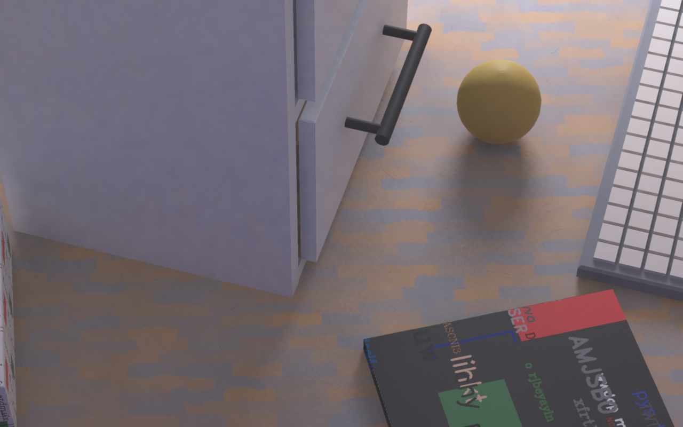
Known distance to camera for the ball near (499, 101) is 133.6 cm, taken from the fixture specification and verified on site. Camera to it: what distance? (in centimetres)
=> 133.6 cm.
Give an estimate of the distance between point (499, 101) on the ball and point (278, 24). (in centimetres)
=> It comes to 30.7 cm.
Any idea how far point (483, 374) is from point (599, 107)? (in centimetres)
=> Straight line: 29.5 cm.
